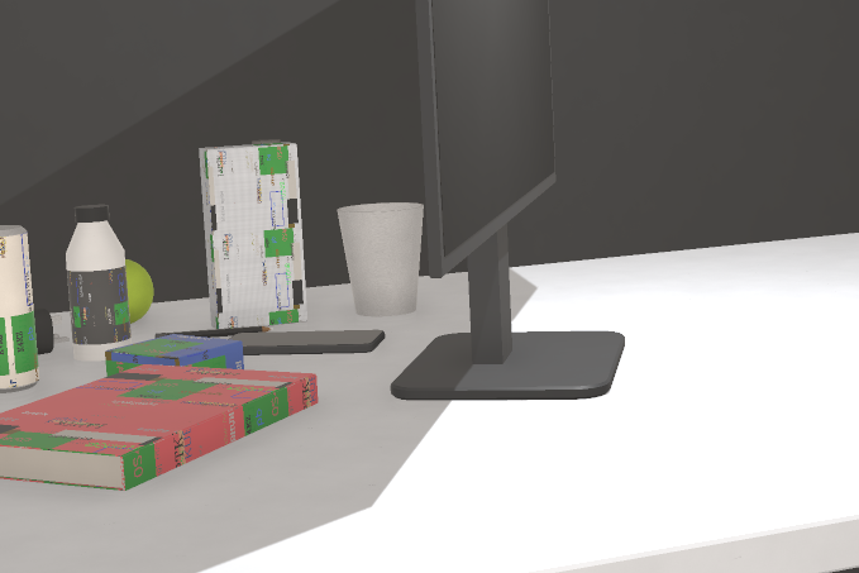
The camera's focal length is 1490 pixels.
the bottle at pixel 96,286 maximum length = 14cm
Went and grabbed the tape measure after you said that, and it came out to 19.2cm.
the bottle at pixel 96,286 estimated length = 19.2cm
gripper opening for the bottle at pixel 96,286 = 6.8cm
